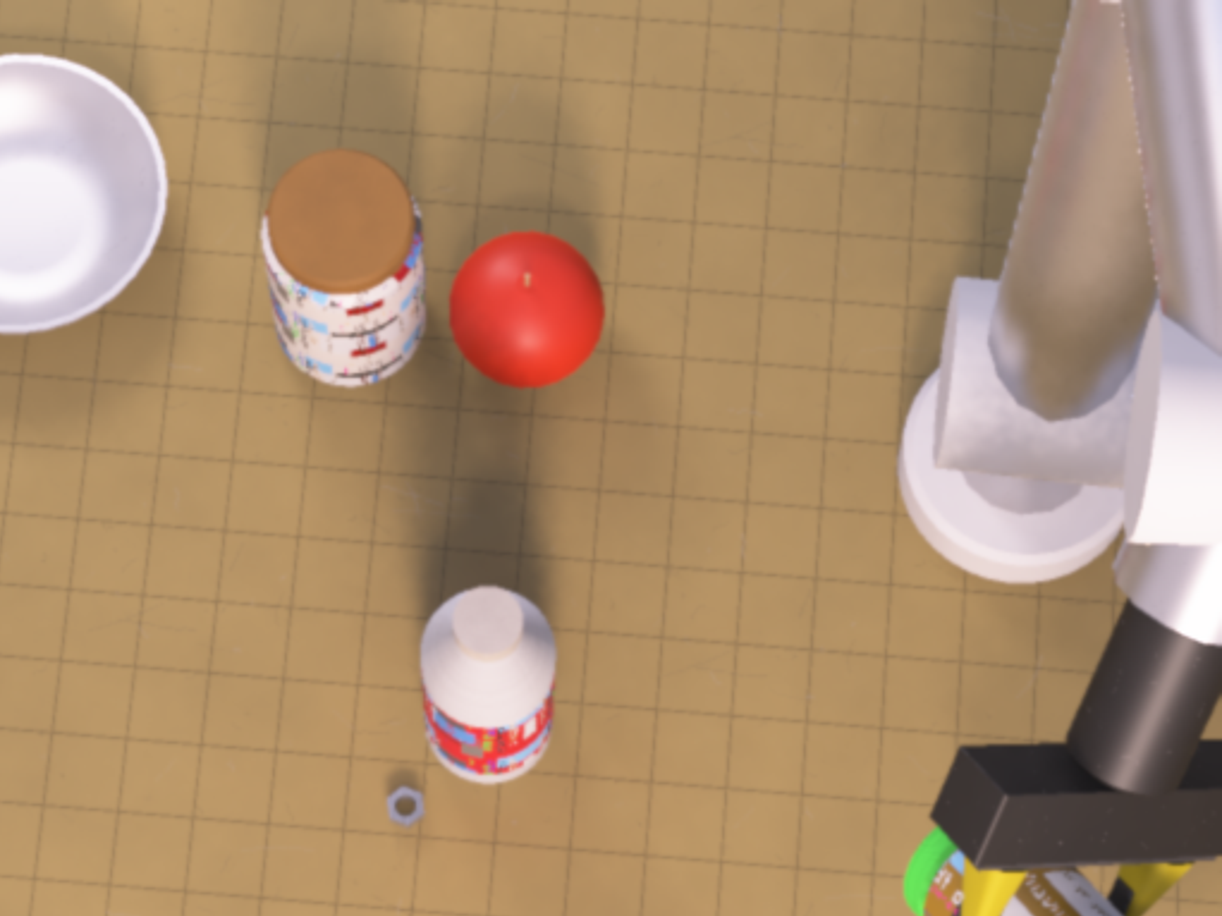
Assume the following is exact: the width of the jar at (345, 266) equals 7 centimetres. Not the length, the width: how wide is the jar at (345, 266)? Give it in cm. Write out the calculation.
Real size ~ 7.0 cm, as given
There's nothing to calculate: the width is 7.0 cm.
